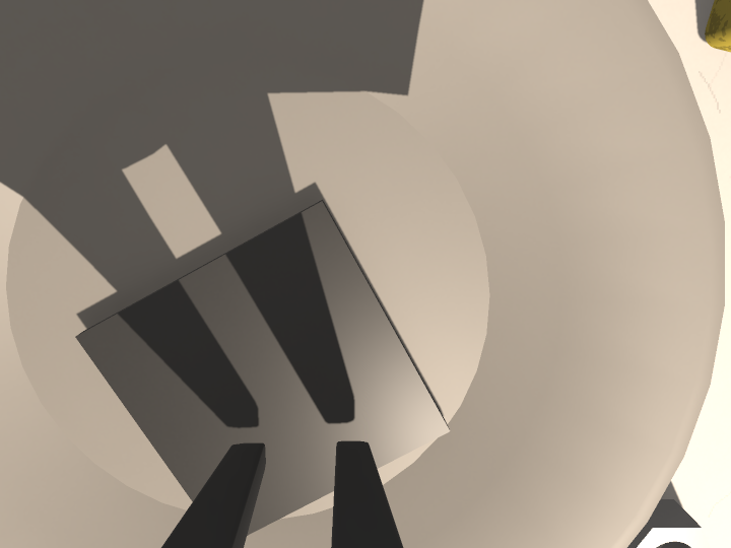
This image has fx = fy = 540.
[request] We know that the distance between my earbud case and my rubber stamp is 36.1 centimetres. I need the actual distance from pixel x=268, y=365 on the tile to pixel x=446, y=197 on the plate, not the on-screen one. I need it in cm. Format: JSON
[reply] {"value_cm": 4.8}
